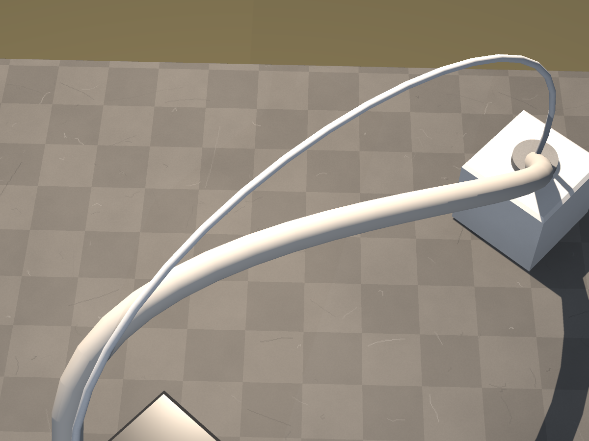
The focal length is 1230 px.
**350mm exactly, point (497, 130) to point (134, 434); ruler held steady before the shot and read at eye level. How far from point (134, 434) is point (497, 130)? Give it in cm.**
35cm

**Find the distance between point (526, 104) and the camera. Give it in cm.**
about 80cm

